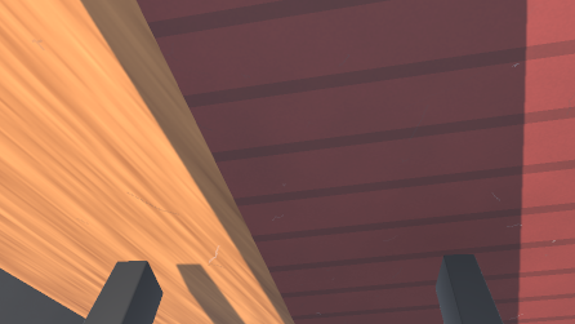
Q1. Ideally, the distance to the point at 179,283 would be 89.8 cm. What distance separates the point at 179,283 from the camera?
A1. Roughly 17.4 cm from the viewpoint.

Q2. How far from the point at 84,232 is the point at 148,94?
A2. Roughly 7.2 cm in a straight line.

